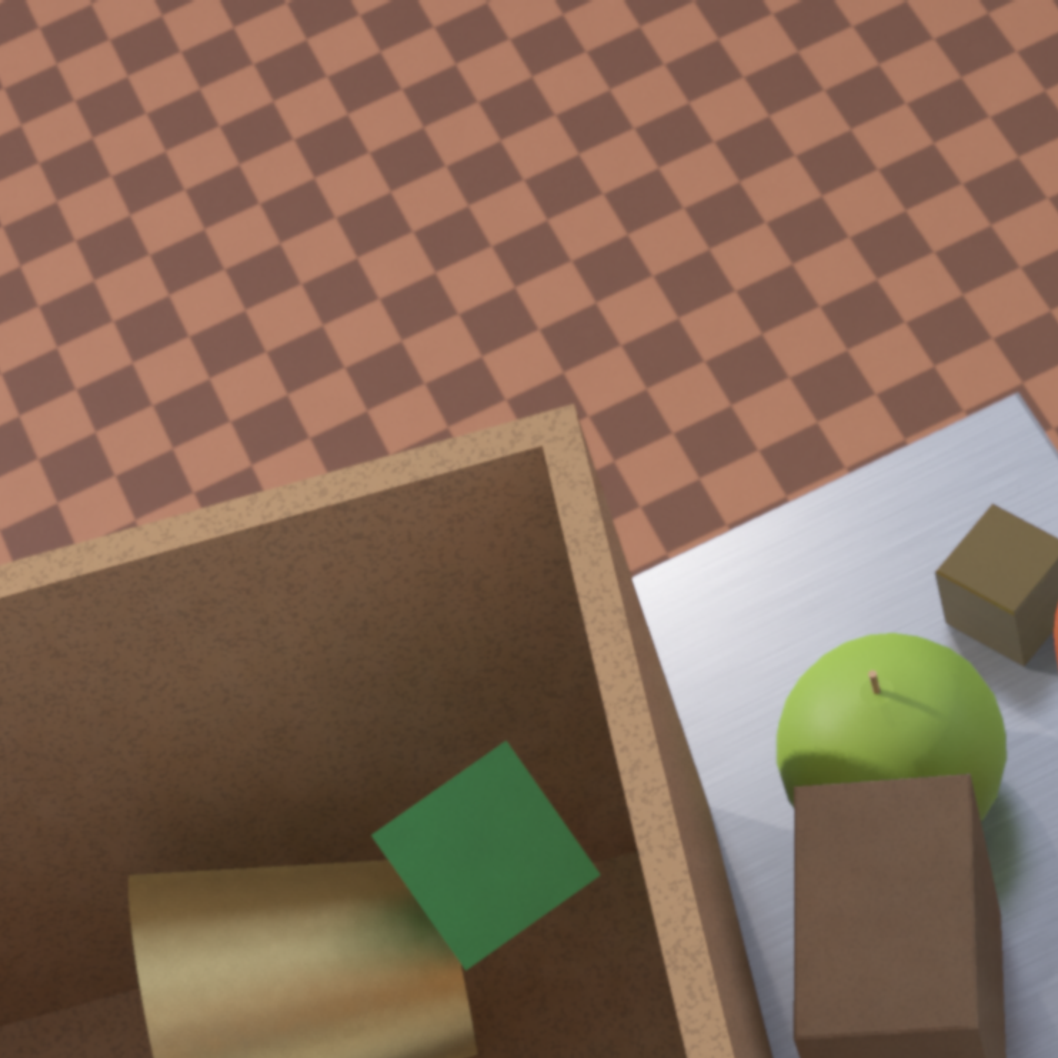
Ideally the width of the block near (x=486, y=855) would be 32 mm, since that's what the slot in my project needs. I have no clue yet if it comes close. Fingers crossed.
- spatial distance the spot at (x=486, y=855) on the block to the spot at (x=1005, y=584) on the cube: 238 mm.
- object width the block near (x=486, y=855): 45 mm.
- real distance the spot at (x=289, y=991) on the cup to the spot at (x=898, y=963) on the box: 174 mm.
